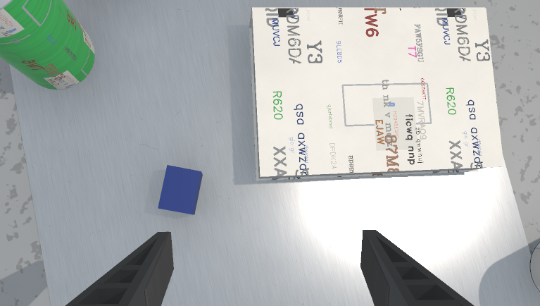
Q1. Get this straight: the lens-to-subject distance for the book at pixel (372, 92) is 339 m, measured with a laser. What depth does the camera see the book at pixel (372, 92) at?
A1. That 339 m doesn't fit this picture. I'd estimate 339 mm.

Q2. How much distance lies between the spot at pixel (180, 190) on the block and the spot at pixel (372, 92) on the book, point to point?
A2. about 154 mm

